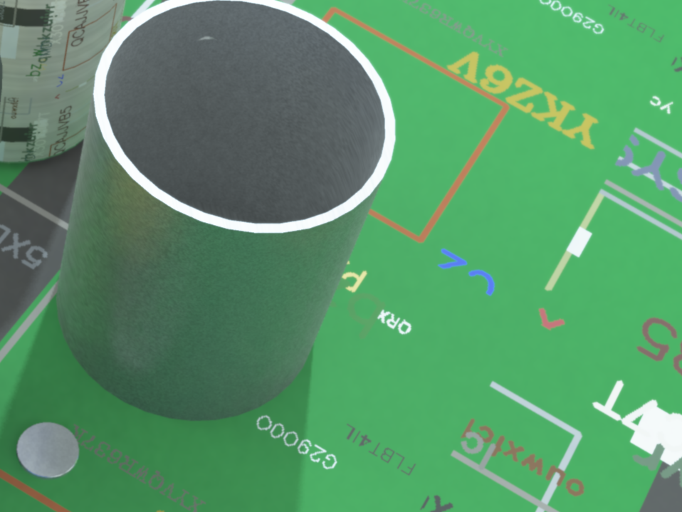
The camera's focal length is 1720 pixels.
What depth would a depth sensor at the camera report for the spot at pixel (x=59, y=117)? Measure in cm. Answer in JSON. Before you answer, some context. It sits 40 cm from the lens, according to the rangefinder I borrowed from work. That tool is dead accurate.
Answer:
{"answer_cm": 40}
